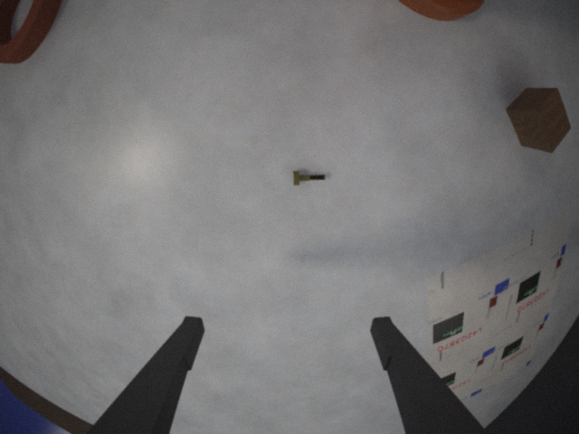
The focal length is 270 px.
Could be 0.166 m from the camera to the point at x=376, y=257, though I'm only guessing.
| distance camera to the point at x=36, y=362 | 0.299 m. |
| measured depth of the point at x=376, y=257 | 0.2 m. |
